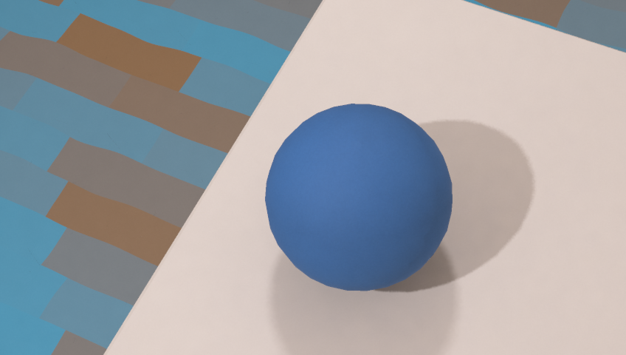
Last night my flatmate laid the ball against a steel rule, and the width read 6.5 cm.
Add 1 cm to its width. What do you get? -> 7.5 cm
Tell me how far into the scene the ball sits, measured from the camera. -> 36.9 cm
